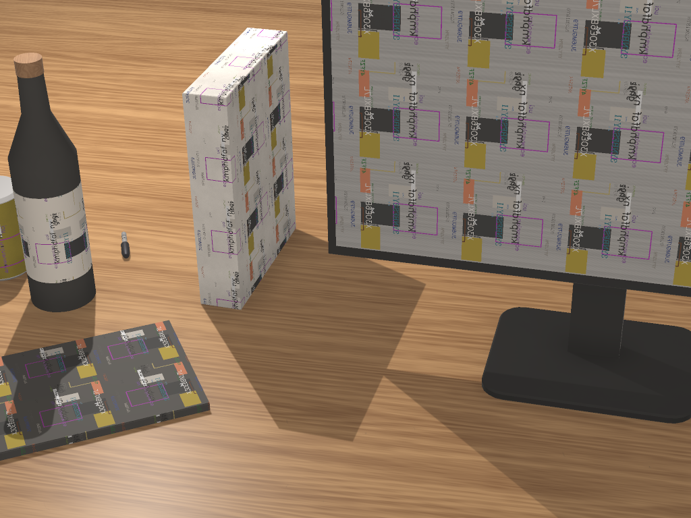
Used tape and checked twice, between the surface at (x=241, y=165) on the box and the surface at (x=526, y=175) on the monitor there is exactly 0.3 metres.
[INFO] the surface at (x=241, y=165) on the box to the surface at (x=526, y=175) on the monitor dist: 0.3 metres
